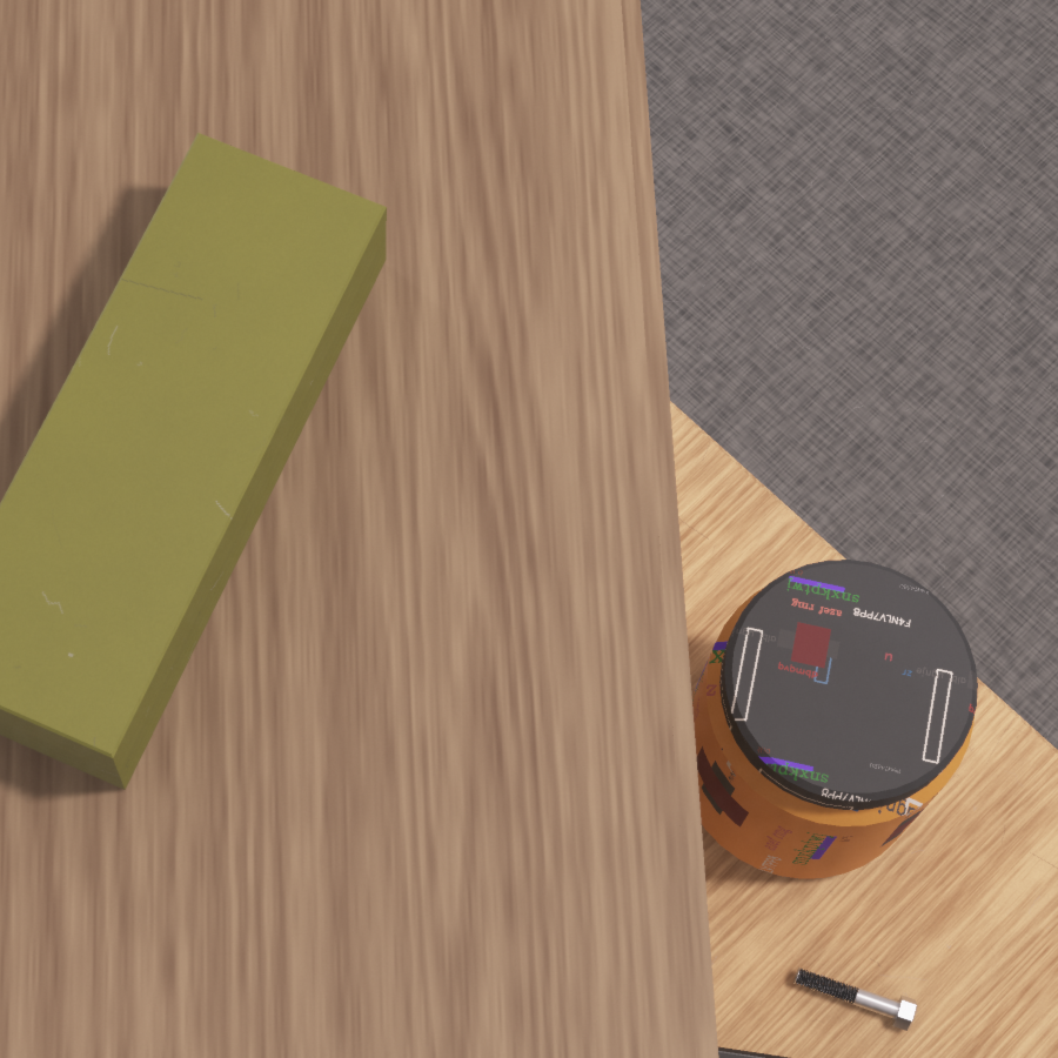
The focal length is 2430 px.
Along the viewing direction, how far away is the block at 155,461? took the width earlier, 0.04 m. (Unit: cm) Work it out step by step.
Actual span = 4.0 cm (from the question)
Endpoints: (53, 403), (264, 507)
Span in pixels = sqrt((264 - 53)^2 + (507 - 403)^2) = 235 px
Distance from the camera = focal length * actual span / span in pixels = 2430 * 4.0 / 235 = 41.4 cm
